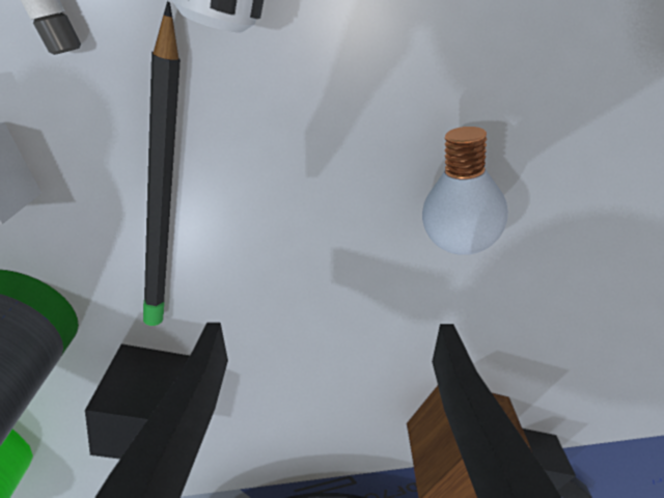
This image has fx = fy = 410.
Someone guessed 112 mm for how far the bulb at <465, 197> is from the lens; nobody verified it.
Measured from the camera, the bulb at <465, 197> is 142 mm away.
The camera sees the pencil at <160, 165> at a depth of 152 mm.
